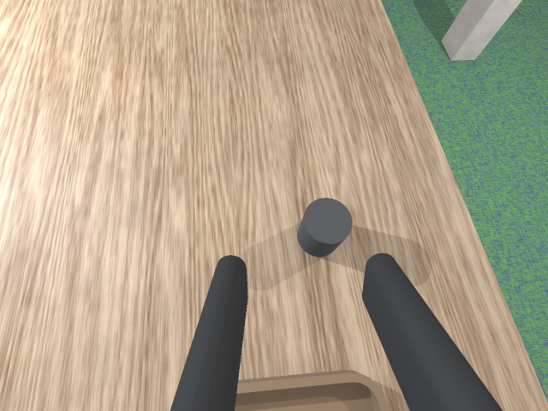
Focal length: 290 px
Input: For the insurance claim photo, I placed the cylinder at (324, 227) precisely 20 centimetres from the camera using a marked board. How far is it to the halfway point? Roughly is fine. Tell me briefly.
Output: It works out to 10 centimetres.
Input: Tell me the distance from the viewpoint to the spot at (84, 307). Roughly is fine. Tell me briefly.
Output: Depth: 21 centimetres.
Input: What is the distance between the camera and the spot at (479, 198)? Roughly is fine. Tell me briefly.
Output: Depth: 101 centimetres.
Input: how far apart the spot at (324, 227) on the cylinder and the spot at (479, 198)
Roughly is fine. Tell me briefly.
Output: Straight line: 106 centimetres.
